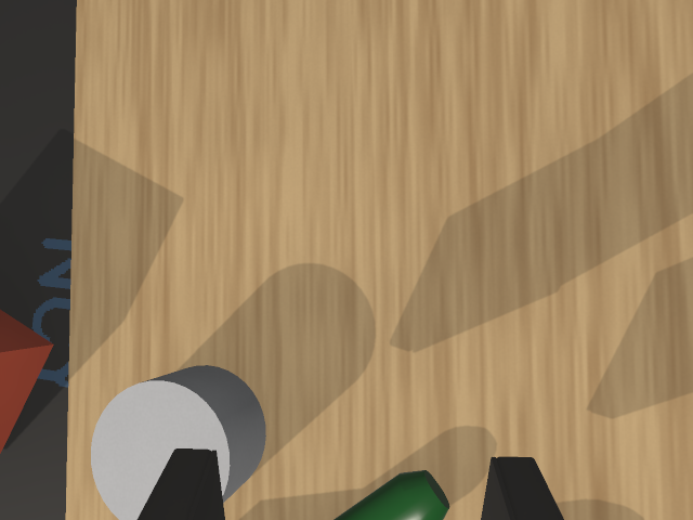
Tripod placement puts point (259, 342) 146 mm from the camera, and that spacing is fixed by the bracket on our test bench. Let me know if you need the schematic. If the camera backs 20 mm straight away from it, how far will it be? 166 mm
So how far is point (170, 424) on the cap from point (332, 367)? 44 mm
